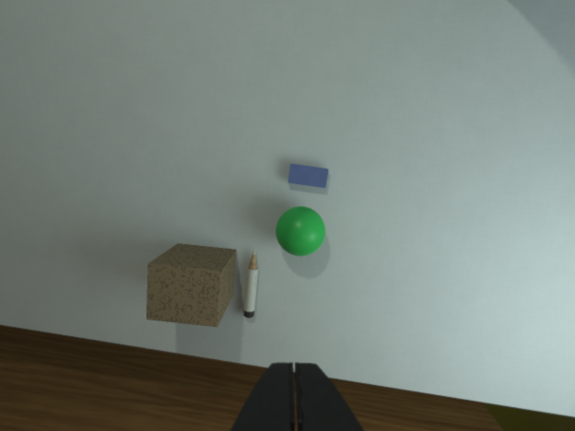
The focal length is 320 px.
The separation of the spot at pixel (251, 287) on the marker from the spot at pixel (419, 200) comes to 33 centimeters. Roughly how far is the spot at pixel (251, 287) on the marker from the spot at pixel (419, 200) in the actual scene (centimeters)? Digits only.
33
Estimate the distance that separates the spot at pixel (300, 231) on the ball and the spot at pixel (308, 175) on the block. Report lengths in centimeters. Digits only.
10
